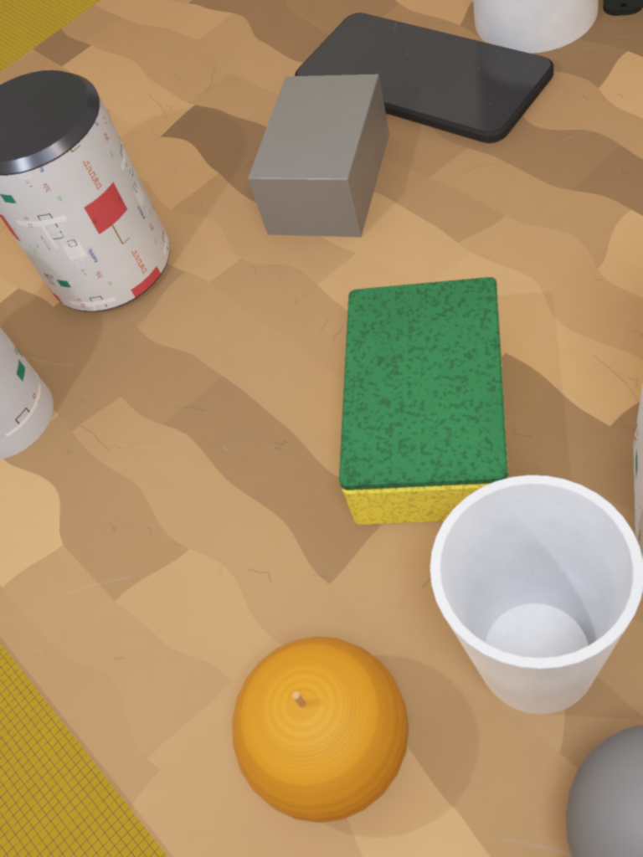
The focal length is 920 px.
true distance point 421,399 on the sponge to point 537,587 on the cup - 9.2 cm.
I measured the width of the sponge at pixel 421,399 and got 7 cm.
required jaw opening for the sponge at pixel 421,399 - 7 cm.
